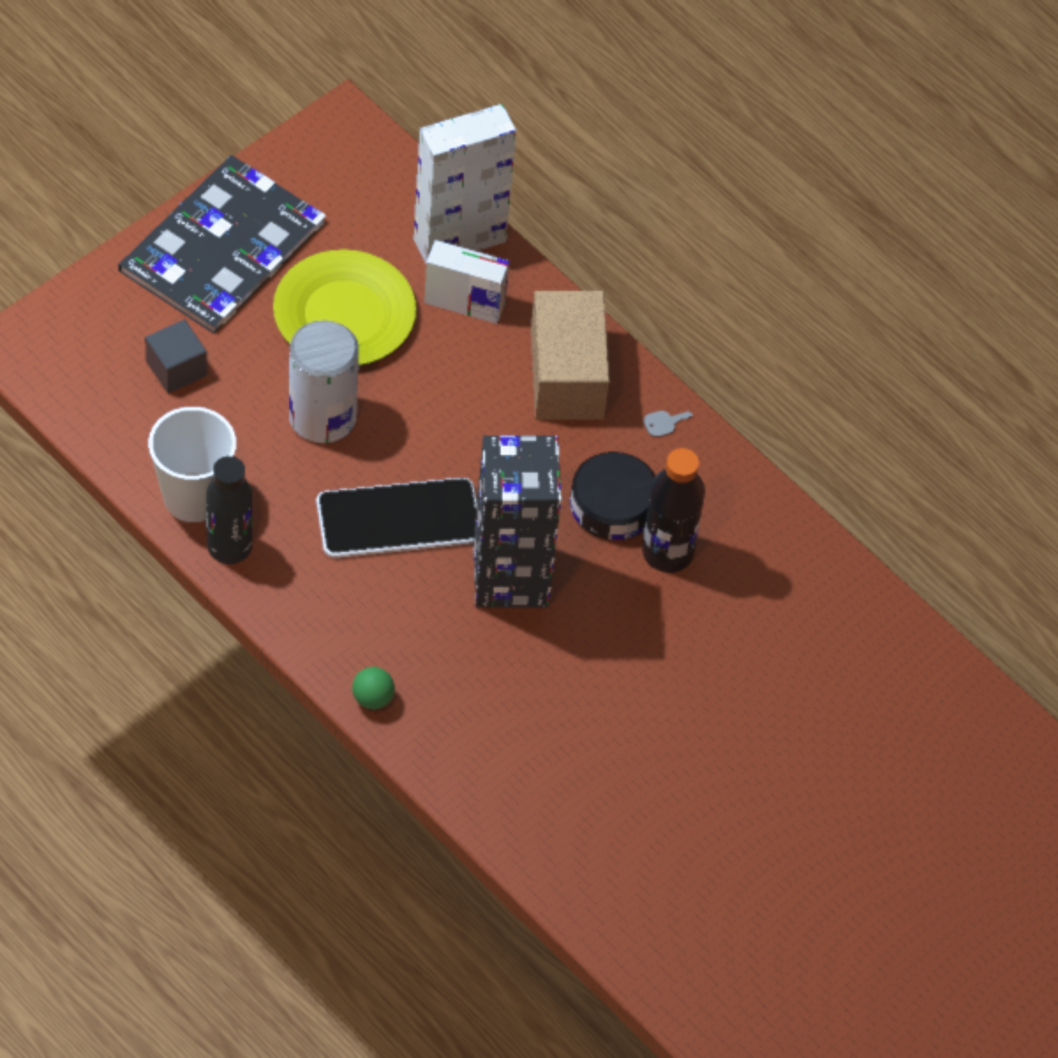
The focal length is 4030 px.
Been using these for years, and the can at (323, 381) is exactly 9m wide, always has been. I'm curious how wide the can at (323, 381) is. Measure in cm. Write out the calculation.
9m can't be right, so I'll go by the picture.
Distance ≈ 386.1 cm
Edges: (290, 381), (357, 381)
Span in the image = 357 - 290 = 67 px
Actual span = distance · span in the image / focal length = 386.1 · 67 / 4030 = 6.4 cm
